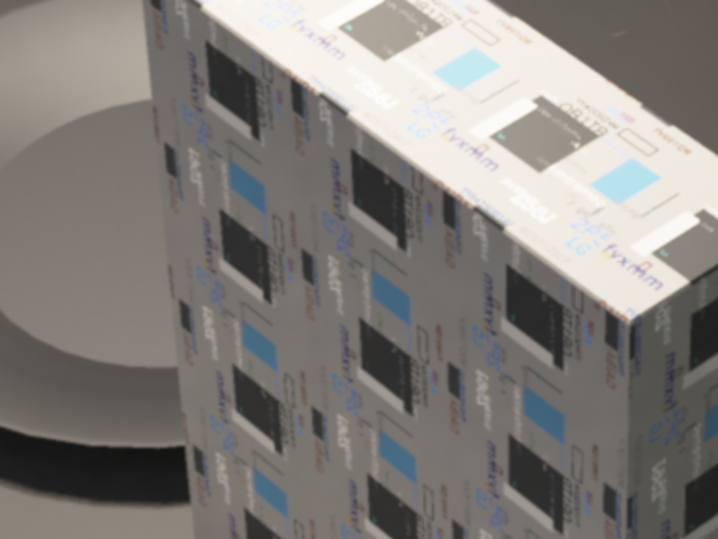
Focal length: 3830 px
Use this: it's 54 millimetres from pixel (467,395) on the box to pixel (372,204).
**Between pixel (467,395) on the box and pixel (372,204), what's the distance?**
54 millimetres.

